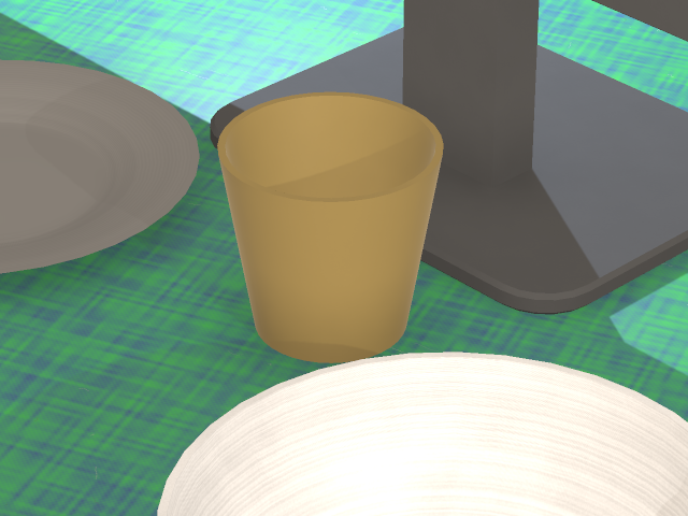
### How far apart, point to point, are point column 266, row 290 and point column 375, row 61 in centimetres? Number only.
23.7

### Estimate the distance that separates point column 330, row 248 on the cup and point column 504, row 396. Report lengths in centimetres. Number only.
11.5

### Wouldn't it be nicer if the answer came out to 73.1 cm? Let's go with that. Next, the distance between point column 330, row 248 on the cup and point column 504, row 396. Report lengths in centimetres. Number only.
11.5

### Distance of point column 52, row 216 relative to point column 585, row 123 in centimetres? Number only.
24.3

